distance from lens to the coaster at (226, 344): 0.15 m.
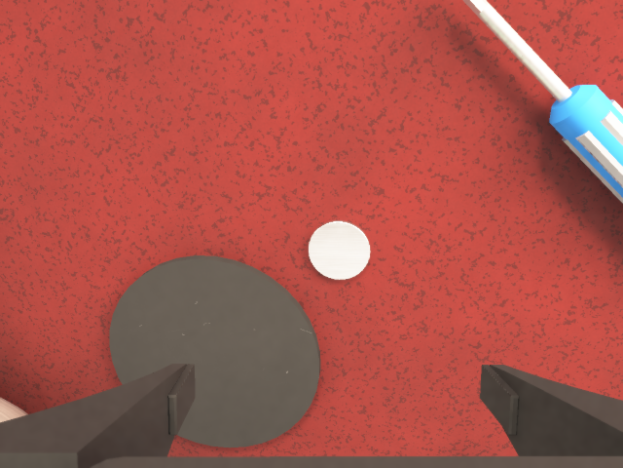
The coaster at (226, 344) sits 0.15 m from the camera.
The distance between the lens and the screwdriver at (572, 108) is 0.11 m.
